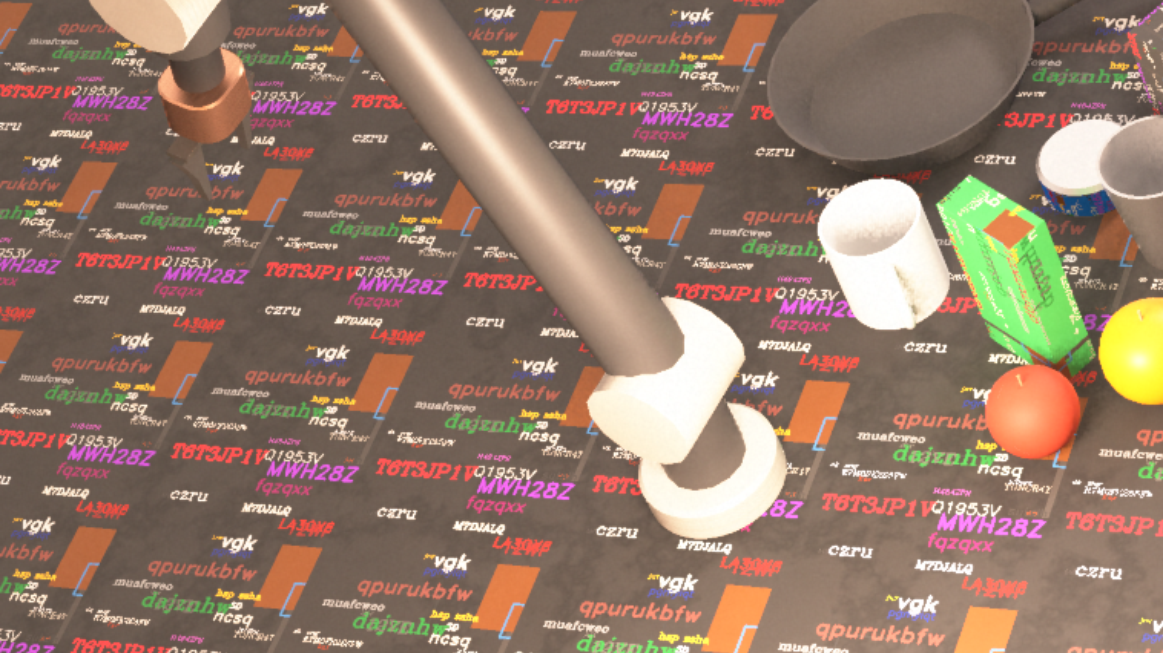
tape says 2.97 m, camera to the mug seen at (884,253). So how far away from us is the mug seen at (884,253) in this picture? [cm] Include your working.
Depth = 297.0 cm, as given
No estimate is needed, so the answer is 297.0 cm.
